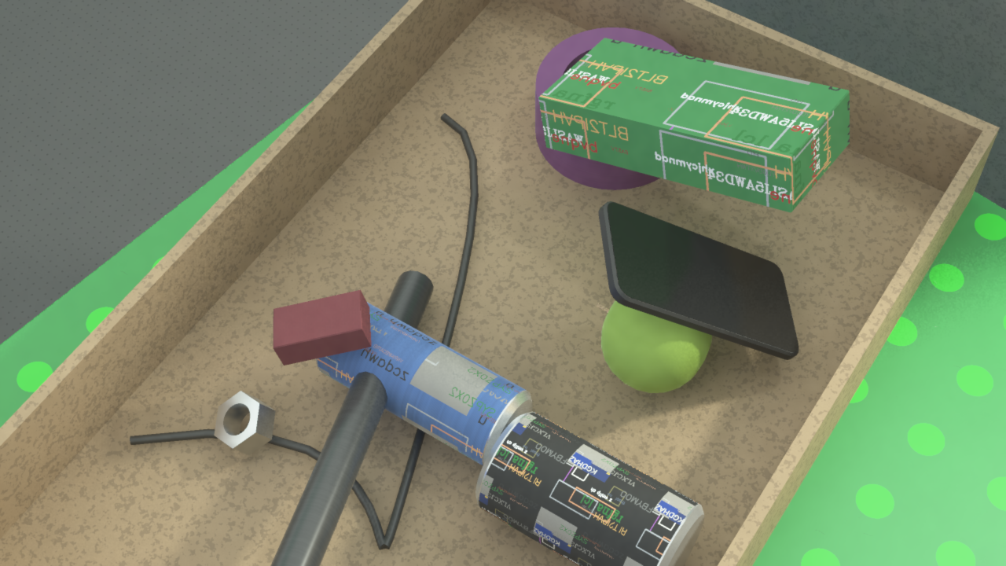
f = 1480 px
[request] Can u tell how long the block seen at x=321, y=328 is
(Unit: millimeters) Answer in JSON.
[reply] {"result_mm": 60}
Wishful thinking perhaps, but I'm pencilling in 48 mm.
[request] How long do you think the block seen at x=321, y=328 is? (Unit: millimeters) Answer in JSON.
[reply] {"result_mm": 60}
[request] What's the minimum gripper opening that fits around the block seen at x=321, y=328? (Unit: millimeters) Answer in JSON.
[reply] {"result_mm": 35}
